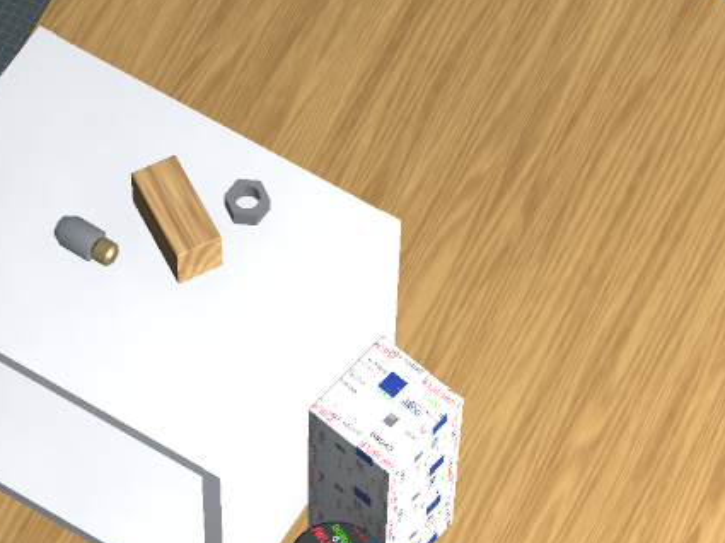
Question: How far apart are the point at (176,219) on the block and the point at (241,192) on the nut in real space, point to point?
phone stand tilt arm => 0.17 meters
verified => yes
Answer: 0.06 meters

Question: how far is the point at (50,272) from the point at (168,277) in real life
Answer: 0.08 meters

